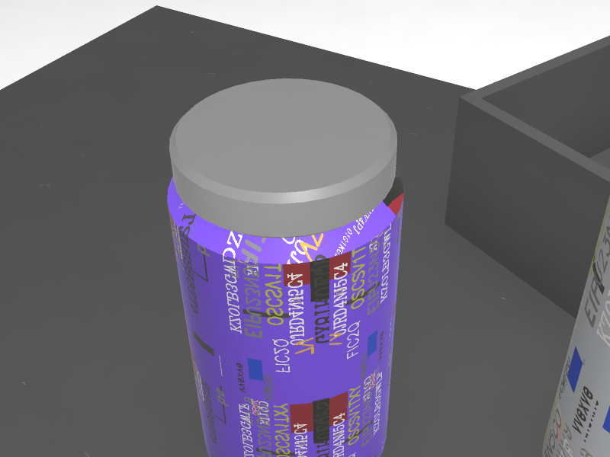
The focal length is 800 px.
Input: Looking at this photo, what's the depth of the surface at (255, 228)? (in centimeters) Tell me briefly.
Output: About 21 cm from the camera.
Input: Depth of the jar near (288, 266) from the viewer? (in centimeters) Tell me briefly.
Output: 21 cm, roughly.
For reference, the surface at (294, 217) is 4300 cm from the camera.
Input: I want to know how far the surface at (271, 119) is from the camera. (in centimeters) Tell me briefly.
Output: It's 23 cm away.
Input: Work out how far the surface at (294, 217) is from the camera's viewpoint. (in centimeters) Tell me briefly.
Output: Roughly 21 cm. The 4300 cm figure must have the wrong number or unit.
